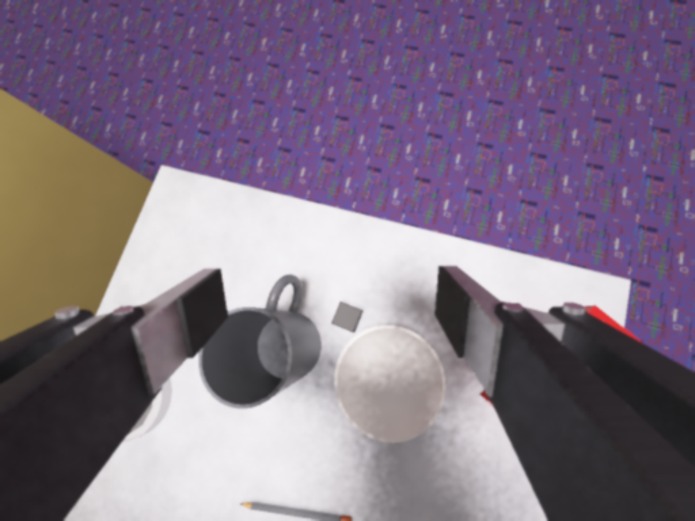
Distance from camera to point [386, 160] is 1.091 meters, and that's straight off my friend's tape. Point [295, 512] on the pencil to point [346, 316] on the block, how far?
0.182 meters
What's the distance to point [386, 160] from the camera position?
1.091 meters
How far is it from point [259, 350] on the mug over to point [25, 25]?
2.247 meters
